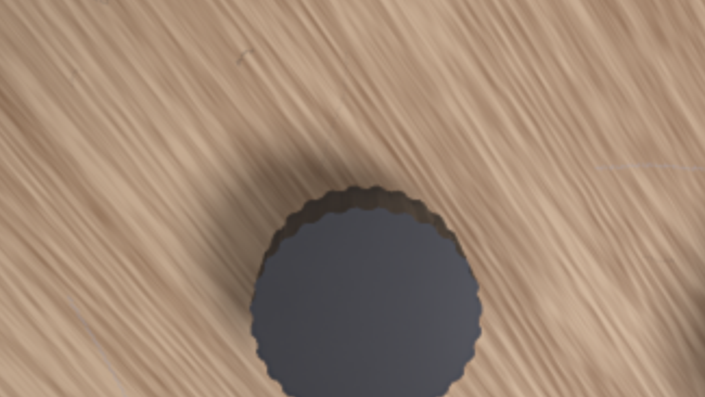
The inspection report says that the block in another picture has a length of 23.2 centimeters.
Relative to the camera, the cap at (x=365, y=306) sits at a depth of 16.7 centimeters.
